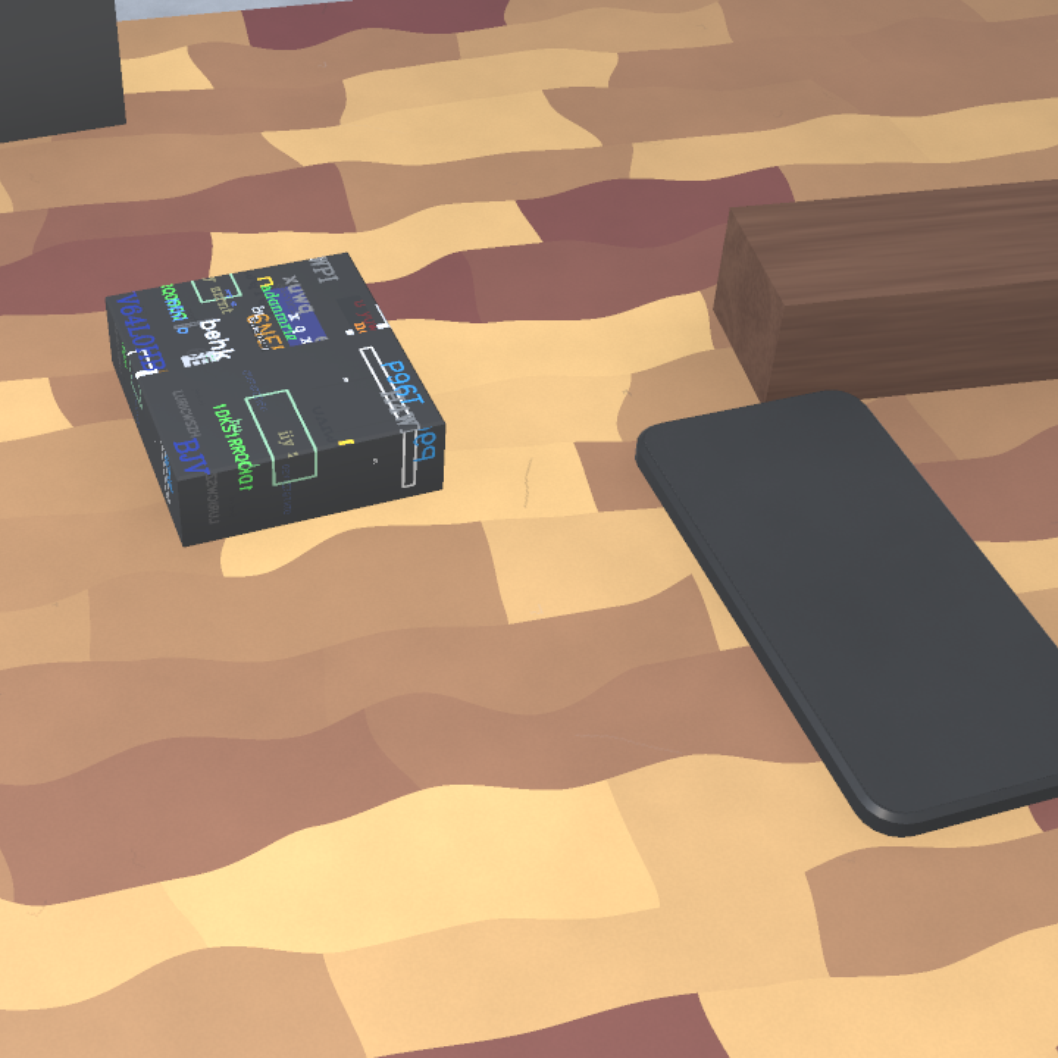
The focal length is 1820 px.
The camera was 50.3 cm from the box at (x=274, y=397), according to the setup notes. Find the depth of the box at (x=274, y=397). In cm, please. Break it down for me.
Distance from the camera = 50.3 cm (as stated)
Answer: 50.3 cm
